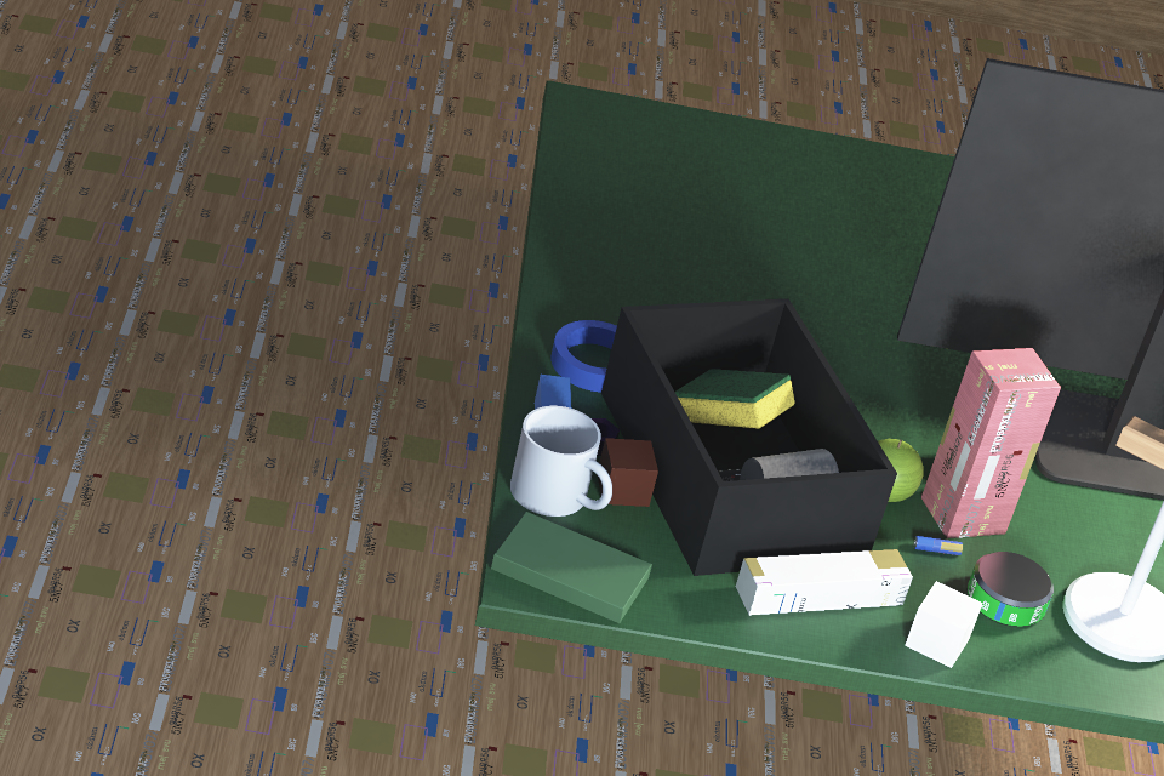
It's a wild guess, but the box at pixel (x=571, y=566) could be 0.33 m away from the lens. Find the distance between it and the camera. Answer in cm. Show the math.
Real size: about 14.4 cm
Endpoints: (506, 538), (637, 594)
Apparent size = sqrt((637 - 506)^2 + (594 - 538)^2) = 142 px
Focal length: about 2480 px
Depth = focal length * real size / apparent size = 2480 * 14.4 / 142 = 251.5 cm
